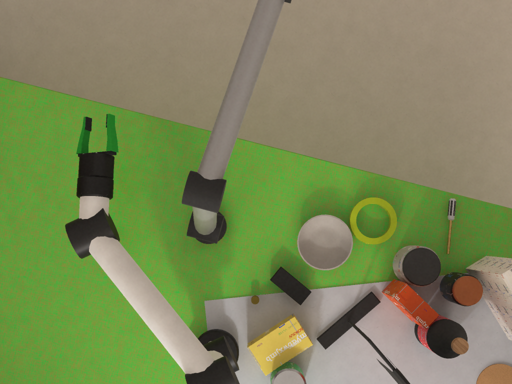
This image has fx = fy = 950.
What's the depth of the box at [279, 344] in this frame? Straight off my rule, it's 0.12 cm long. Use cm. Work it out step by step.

0.12 cm can't be right, so I'll go by the picture.
Actual size ≈ 12.0 cm
Edge pixels: (255, 360), (303, 329)
Size in the image = √((303 − 255)² + (360 − 329)²) = 57 px
Depth = focal length × actual size / size in the image = 950 × 12.0 / 57 = 200.0 cm
